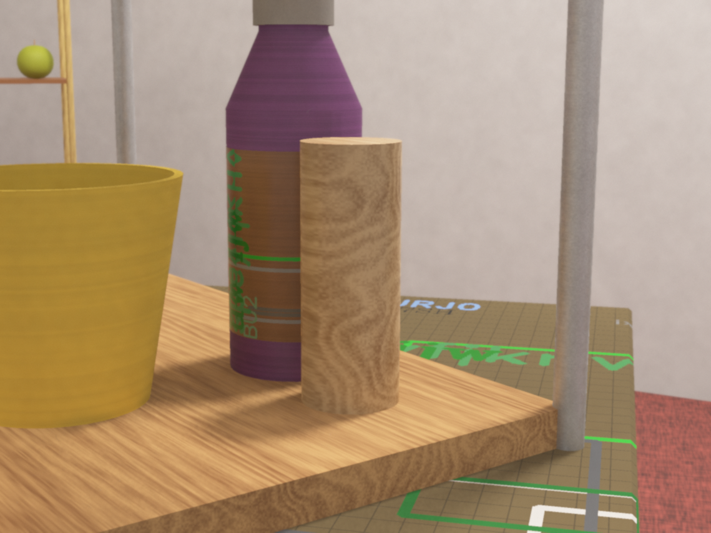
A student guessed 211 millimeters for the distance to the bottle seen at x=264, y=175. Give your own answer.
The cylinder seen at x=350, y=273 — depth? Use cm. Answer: 35.8 cm.
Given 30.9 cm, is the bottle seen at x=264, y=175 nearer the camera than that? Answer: No.
